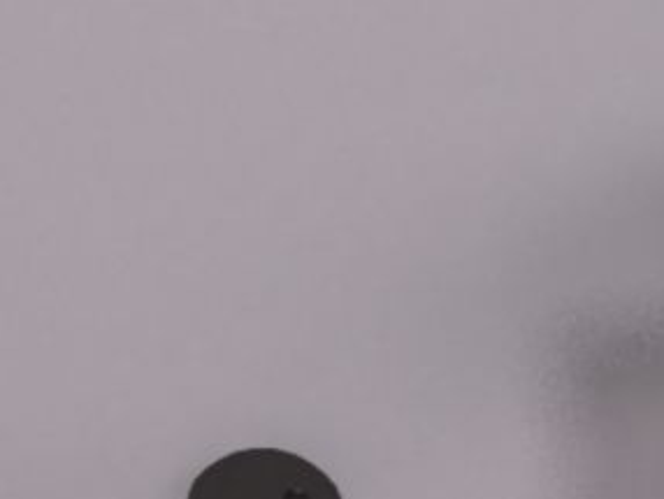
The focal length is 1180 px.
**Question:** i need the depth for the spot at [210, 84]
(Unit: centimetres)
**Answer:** The range from the camera to the spot at [210, 84] is 14.8 centimetres.

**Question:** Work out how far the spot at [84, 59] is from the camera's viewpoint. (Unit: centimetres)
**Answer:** The camera sees the spot at [84, 59] at a depth of 14.6 centimetres.

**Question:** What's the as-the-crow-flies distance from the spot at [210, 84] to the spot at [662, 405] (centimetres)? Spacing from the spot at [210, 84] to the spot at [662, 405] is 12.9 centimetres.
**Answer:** Straight-line distance, the spot at [210, 84] to the spot at [662, 405]: 12.9 centimetres.

